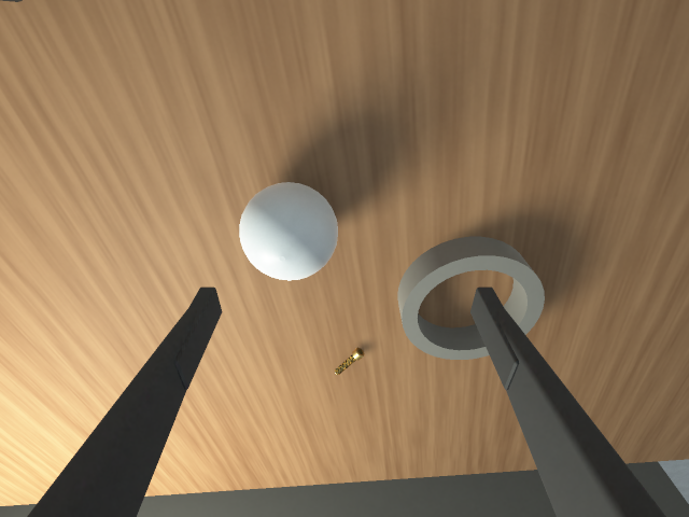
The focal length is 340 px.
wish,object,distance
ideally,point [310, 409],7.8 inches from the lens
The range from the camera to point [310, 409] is 13.7 inches.
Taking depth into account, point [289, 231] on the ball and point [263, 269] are 1.2 inches apart.
